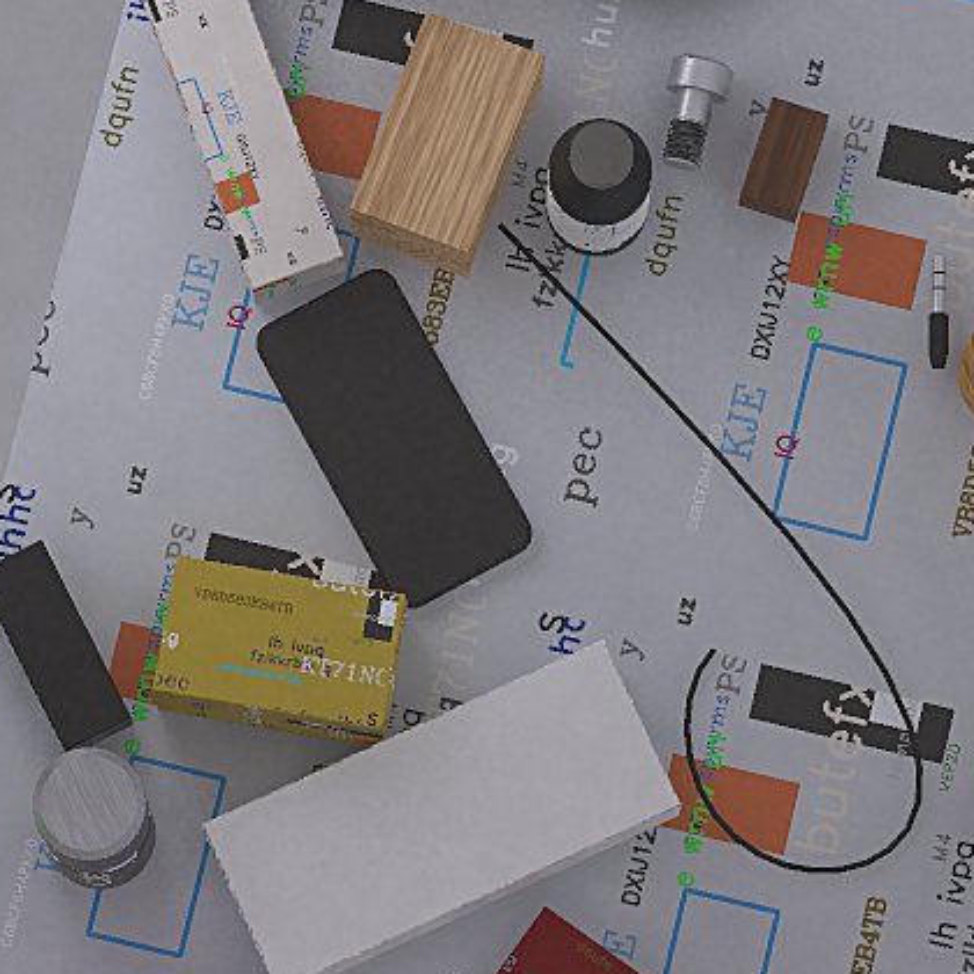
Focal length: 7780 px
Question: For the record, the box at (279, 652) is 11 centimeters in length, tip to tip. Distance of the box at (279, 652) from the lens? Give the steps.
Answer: Physical span = 11.0 cm (as stated)
Edges: (162, 631), (395, 671)
Span in pixels = sqrt((395 - 162)^2 + (671 - 631)^2) = 236 px
Distance from the camera = focal length * physical span / span in pixels = 7780 * 11.0 / 236 = 362.6 cm
